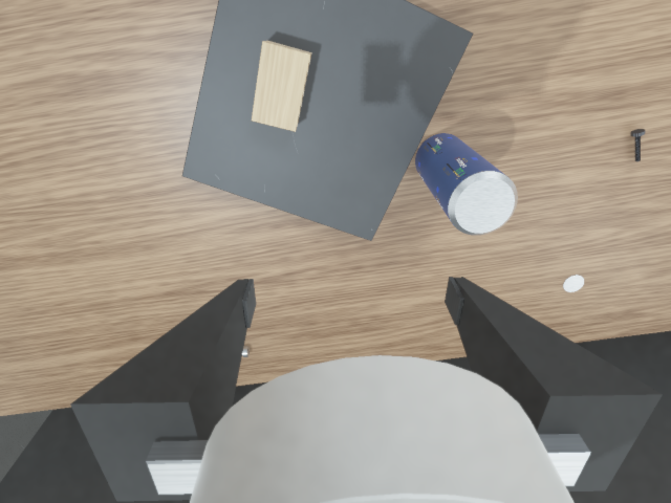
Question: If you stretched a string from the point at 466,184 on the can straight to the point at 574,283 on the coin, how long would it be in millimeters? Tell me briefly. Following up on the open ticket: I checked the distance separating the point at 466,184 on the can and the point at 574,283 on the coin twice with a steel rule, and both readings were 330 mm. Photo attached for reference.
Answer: Straight line: 330 mm.

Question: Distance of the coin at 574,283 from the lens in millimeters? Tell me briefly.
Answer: 534 mm from the camera.

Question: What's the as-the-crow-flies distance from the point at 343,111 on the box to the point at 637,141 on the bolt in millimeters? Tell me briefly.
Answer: Straight line: 333 mm.

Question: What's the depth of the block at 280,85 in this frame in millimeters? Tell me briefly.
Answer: 348 mm.

